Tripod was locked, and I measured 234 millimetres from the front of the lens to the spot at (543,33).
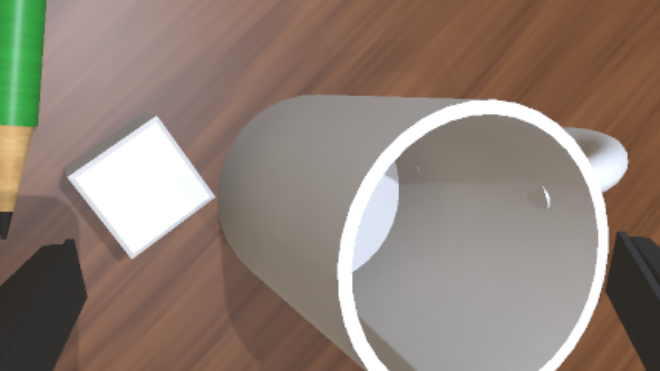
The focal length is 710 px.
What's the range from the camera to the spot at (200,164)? approx. 197 millimetres
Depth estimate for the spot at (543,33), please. 234 millimetres
